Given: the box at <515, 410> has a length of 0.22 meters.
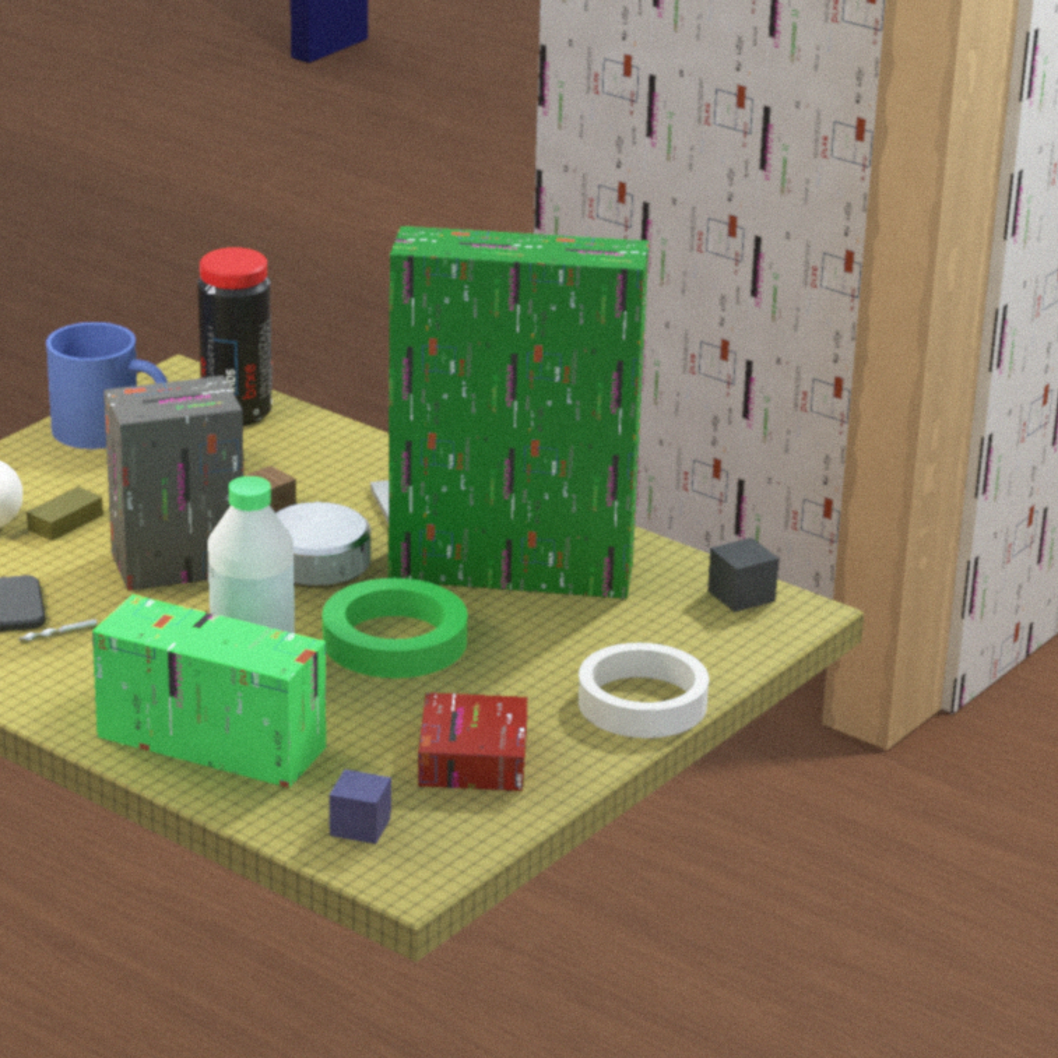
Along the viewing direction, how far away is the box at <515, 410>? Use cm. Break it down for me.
True size = 22.0 cm (as stated)
Opposite edges: (502, 588), (520, 233)
Apparent size = sqrt((520 - 502)^2 + (588 - 233)^2) = 355 px
Focal length: about 3150 px
Distance from the camera = focal length * true size / apparent size = 3150 * 22.0 / 355 = 195.2 cm
